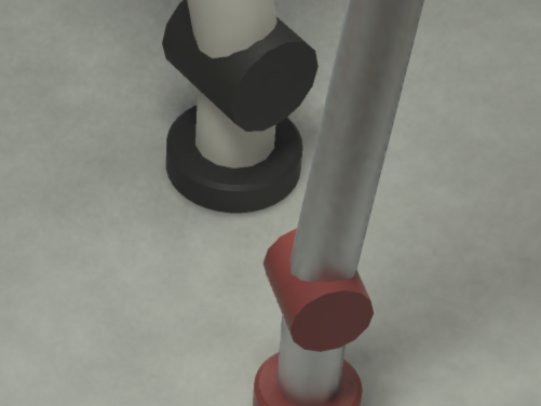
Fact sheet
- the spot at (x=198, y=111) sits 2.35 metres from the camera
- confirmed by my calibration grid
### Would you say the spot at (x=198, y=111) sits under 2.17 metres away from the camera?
no

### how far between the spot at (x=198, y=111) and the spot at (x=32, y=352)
Straight line: 0.31 metres.

